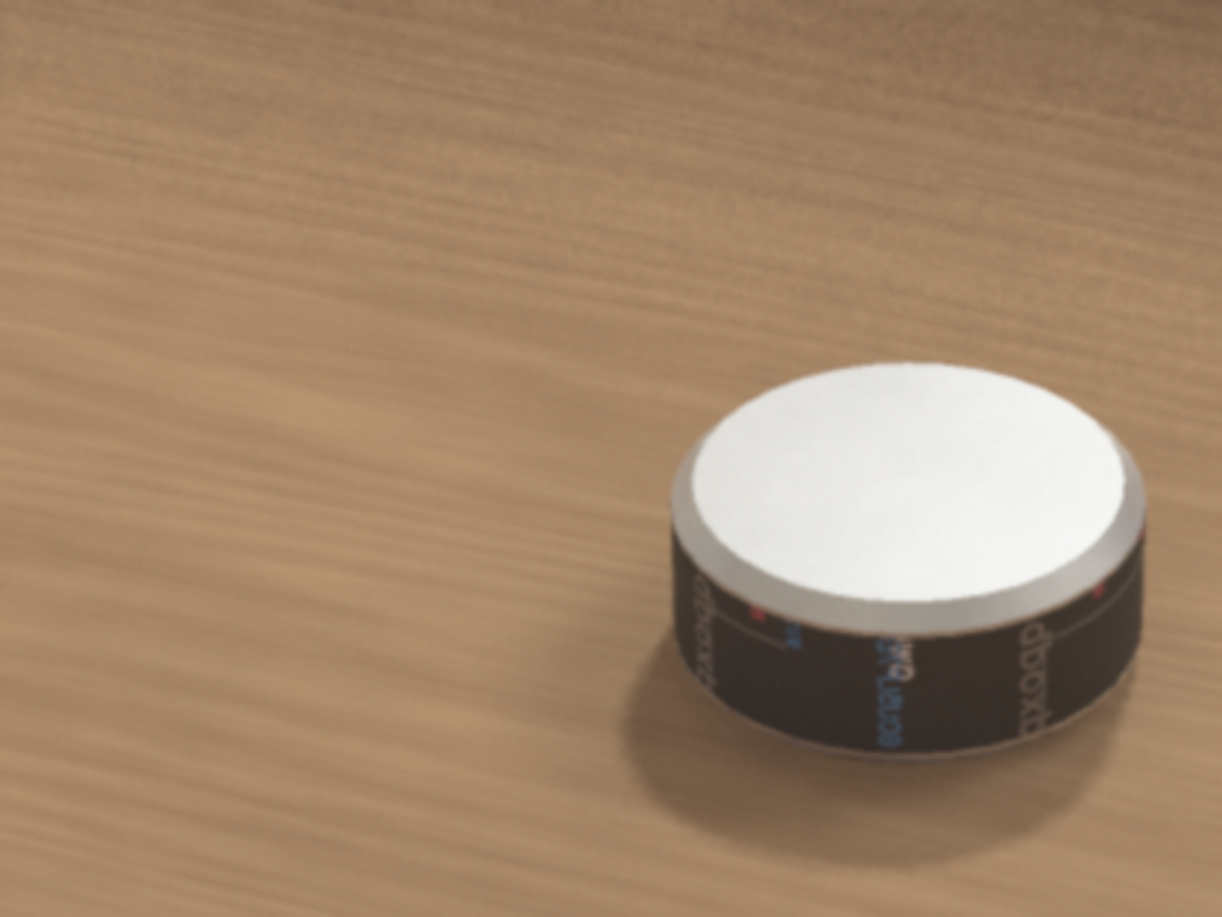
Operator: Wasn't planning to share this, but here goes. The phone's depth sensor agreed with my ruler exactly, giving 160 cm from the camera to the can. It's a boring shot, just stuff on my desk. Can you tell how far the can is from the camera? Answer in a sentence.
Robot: That's 160 cm.
